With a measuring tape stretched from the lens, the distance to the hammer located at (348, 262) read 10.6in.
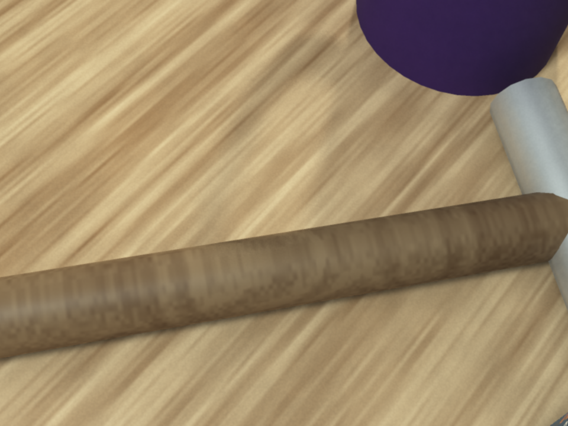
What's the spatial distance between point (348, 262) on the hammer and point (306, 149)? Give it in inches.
2.5in.

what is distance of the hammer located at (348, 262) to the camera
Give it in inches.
10.6in.

